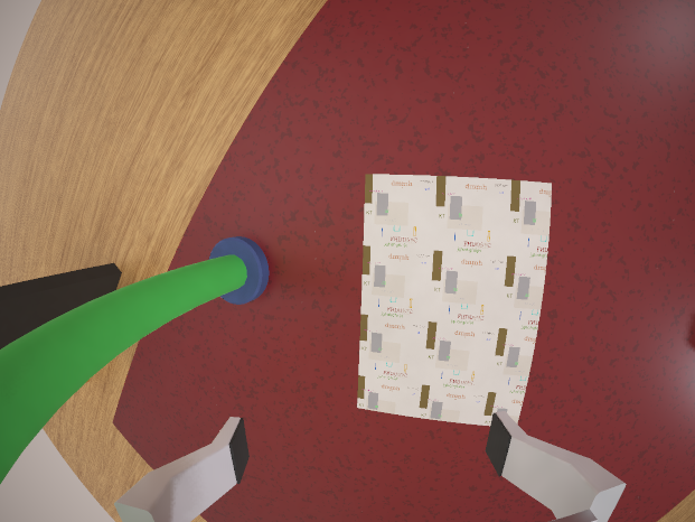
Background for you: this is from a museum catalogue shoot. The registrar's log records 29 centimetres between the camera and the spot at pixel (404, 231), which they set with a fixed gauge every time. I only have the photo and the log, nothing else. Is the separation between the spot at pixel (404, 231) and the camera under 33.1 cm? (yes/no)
yes
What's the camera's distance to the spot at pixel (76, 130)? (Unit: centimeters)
Depth: 139.5 cm.
